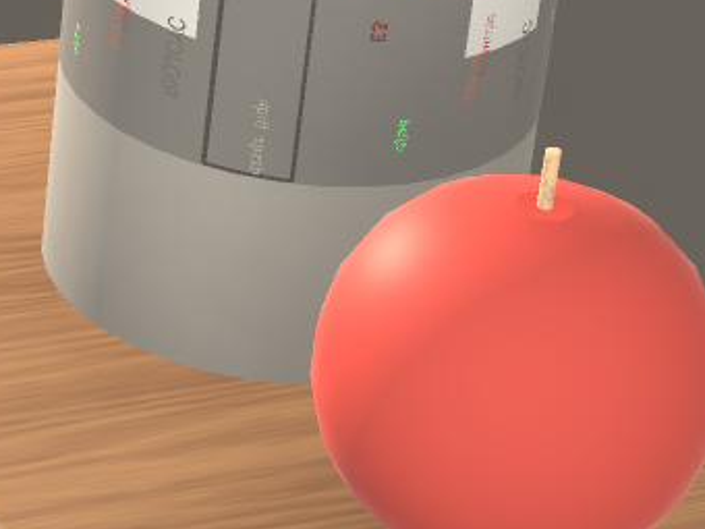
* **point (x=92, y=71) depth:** 687 millimeters.
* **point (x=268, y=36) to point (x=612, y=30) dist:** 182 millimeters.
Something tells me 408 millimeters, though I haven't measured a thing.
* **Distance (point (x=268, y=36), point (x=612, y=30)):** 182 millimeters.
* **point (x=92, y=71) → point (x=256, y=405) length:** 65 millimeters.
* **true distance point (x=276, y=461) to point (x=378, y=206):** 48 millimeters.
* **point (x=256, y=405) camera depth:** 686 millimeters.
